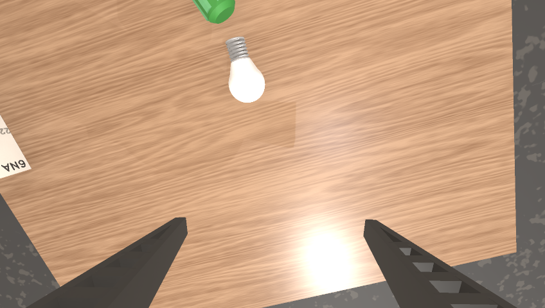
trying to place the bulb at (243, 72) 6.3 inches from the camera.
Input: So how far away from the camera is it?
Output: 5.9 inches
